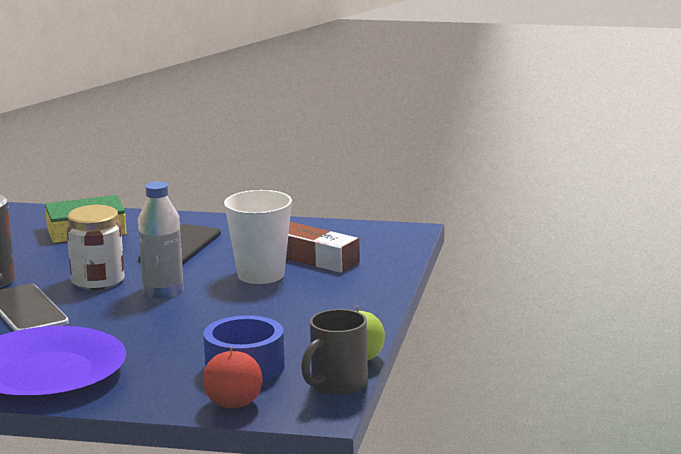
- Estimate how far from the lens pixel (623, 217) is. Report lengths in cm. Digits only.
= 466
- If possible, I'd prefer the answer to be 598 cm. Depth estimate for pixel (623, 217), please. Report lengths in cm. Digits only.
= 466
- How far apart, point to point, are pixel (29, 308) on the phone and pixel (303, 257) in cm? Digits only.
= 39
